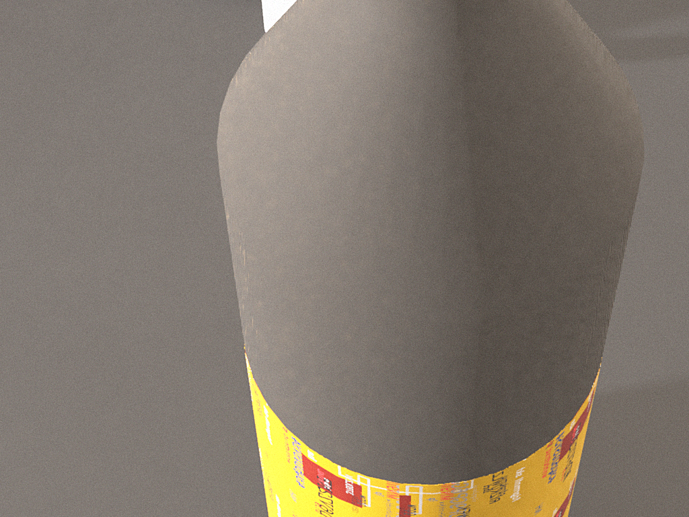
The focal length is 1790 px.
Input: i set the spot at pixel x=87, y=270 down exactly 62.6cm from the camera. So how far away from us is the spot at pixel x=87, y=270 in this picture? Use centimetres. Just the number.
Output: 62.6
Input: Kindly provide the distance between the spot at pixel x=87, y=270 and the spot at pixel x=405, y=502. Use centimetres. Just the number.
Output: 23.5
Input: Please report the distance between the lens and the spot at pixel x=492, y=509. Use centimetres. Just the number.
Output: 43.3
